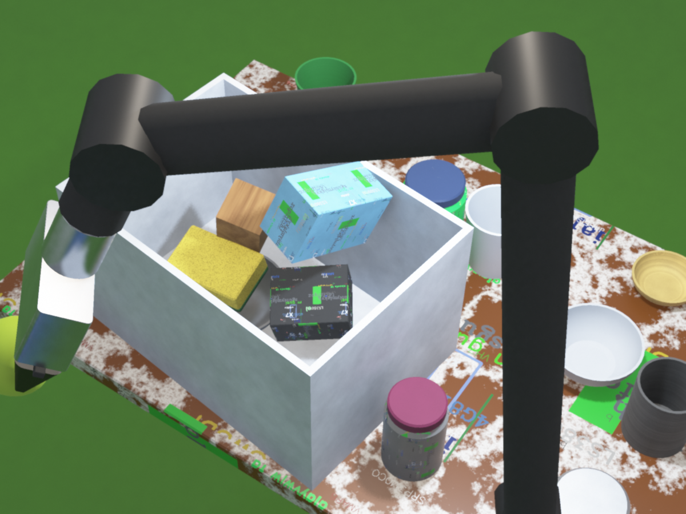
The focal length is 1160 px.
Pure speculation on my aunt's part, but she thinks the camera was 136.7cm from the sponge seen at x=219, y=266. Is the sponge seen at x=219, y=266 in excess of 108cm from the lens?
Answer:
Yep
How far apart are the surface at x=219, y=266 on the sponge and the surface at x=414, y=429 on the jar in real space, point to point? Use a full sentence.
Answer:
The segment joining the surface at x=219, y=266 on the sponge and the surface at x=414, y=429 on the jar has a length of 33.3cm.
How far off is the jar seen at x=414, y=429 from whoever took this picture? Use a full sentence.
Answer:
The range from the camera to the jar seen at x=414, y=429 is 120.4cm.
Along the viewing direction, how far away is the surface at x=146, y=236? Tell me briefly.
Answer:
Measured from the camera, the surface at x=146, y=236 is 144.1cm away.
